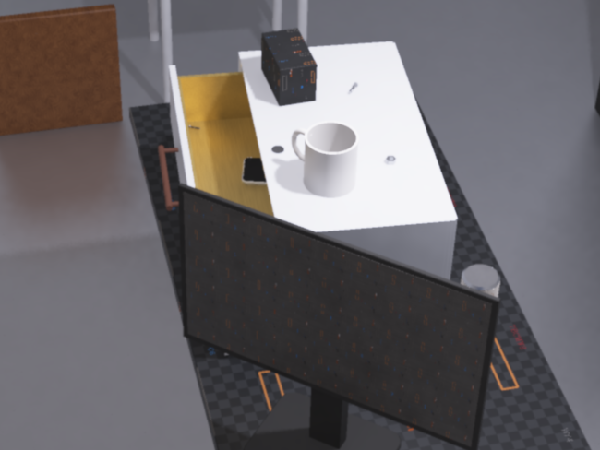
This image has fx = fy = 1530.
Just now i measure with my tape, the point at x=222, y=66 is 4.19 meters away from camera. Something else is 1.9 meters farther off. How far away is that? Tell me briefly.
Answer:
Going by the figure you gave, it's 6.09 meters.
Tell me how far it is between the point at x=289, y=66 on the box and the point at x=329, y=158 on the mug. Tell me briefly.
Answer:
It comes to 0.25 meters.
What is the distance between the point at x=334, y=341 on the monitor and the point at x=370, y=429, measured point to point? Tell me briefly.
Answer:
0.24 meters
